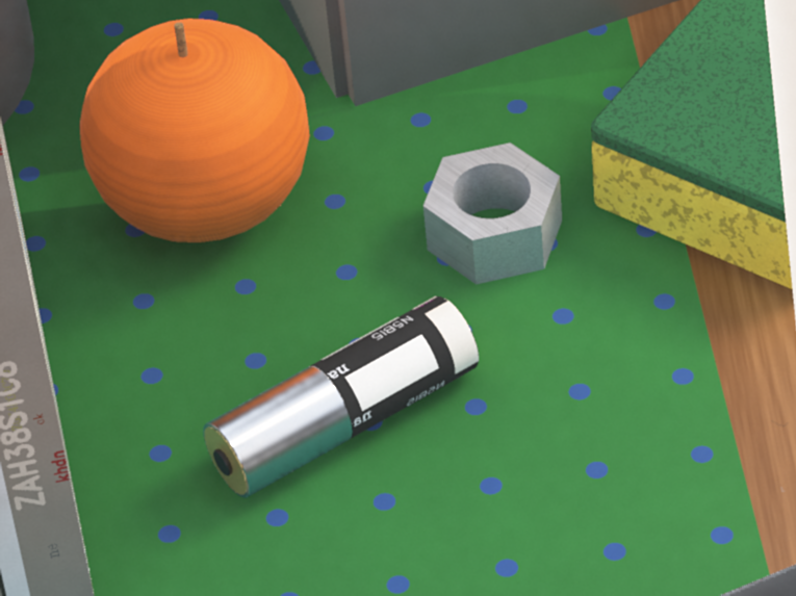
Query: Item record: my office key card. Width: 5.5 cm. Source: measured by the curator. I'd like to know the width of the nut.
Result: 4 cm
